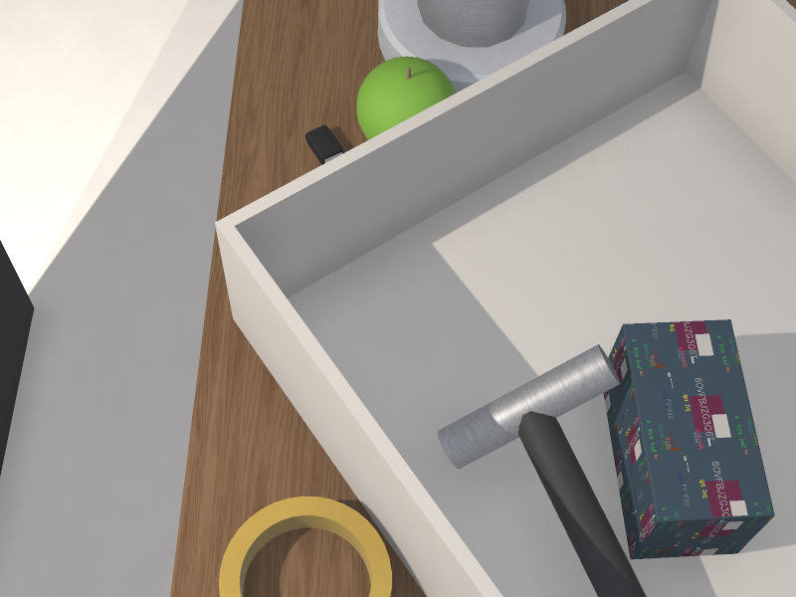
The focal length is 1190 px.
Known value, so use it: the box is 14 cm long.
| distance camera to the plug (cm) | 84.8 |
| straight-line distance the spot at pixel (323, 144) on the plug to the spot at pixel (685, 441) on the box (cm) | 33.6 |
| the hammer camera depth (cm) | 68.7 |
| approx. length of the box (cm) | 14 |
